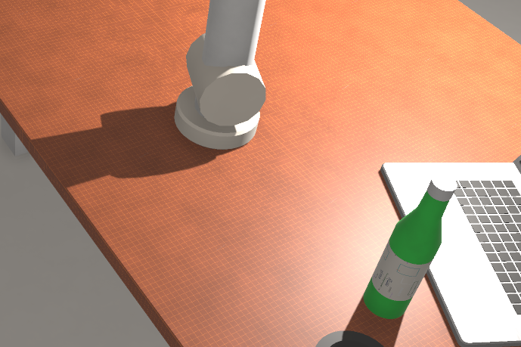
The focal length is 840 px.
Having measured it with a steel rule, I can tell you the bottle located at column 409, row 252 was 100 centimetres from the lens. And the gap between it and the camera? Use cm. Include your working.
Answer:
Distance = 100.0 cm (from the question)
So the depth is 100.0 cm.
